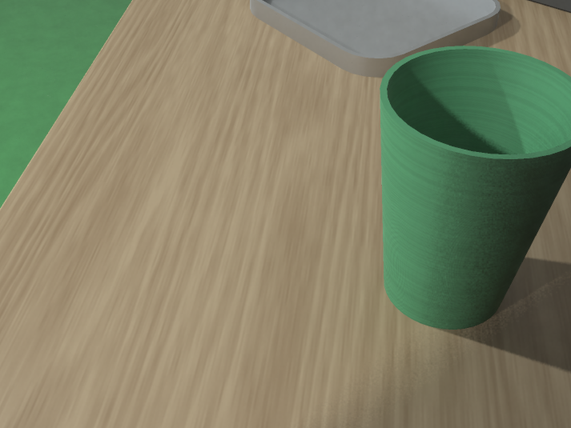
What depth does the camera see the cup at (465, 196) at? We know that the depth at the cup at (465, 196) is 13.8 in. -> 13.8 in
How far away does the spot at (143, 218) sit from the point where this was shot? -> roughly 19.9 in
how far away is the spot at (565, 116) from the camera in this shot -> roughly 15.2 in
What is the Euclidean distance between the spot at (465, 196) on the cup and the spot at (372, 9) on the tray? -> roughly 17.4 in
